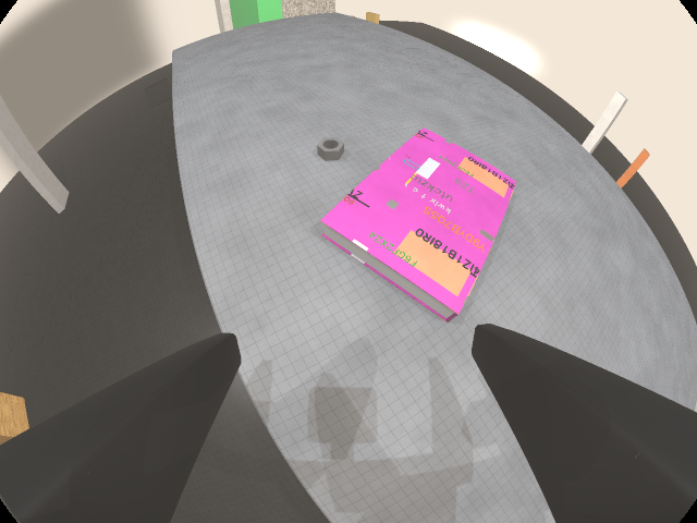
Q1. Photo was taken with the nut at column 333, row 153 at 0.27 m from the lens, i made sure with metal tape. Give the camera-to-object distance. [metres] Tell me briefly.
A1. From what you told me, 0.27 m.

